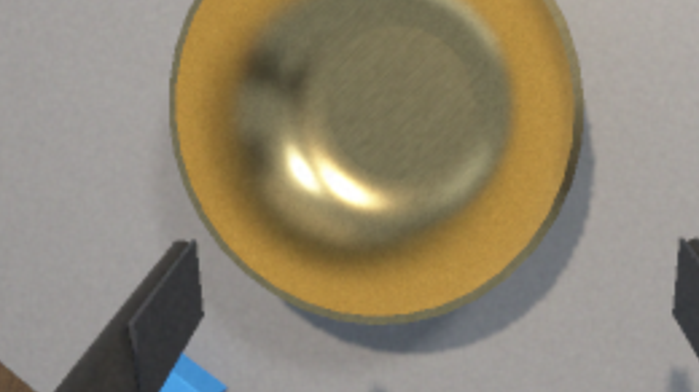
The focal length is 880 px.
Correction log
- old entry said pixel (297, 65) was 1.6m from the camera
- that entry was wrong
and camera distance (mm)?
320 mm
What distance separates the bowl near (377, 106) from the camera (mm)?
315 mm
